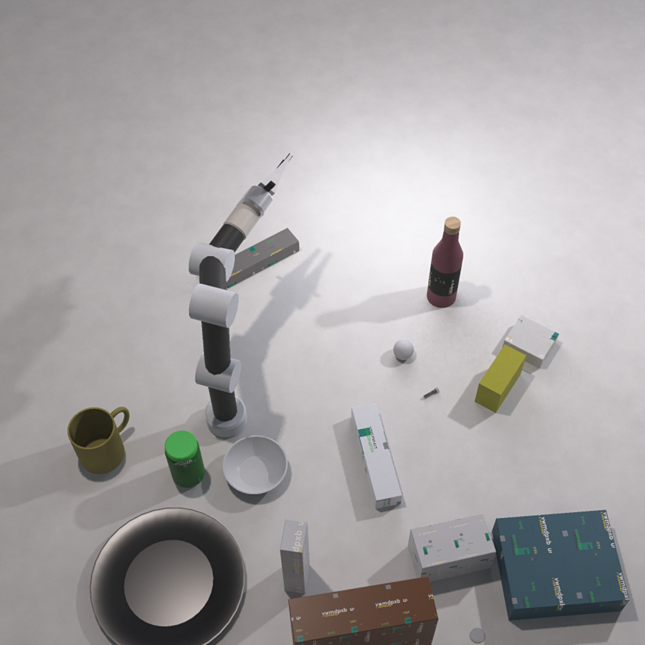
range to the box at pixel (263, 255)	2 m
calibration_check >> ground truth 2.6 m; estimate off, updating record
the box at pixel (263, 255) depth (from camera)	2.6 m
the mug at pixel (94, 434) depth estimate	2.3 m
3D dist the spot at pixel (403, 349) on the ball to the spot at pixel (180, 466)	0.6 m
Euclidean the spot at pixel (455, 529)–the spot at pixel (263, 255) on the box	0.9 m
